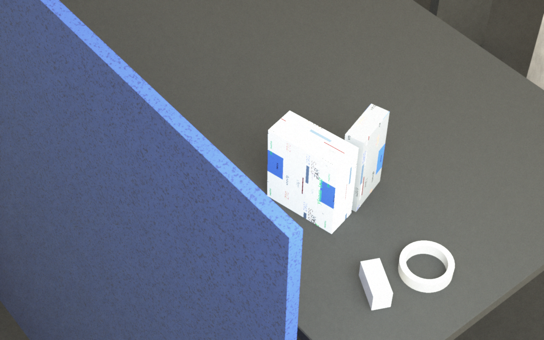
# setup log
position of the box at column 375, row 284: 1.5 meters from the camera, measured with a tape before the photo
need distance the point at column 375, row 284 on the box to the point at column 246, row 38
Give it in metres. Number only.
0.7
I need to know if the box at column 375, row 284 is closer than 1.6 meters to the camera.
Yes
